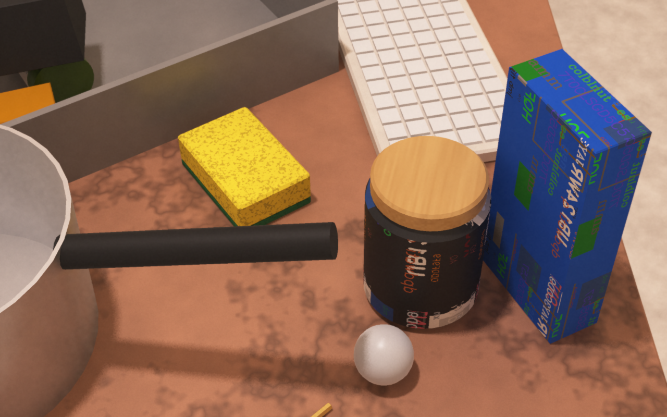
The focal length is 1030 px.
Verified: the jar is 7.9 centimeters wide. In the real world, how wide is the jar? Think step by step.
Physical size ≈ 7.9 cm (your figure)
There's nothing to calculate: the width is 7.9 cm.
